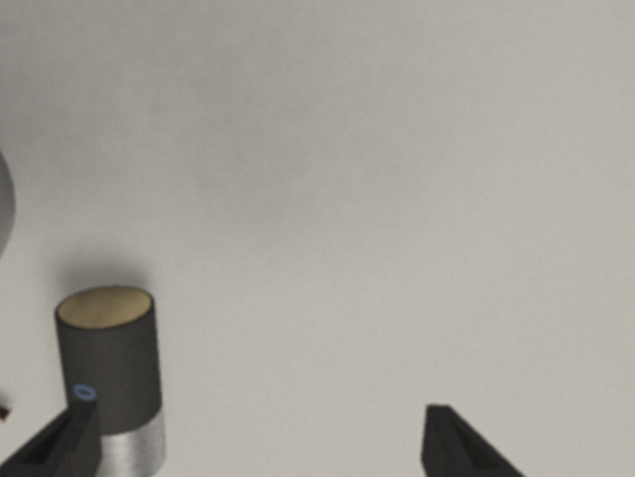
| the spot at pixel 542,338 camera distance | 193 millimetres |
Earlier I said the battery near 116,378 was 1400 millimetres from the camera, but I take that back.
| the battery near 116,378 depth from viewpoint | 157 millimetres |
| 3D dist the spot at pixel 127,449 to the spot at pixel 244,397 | 39 millimetres |
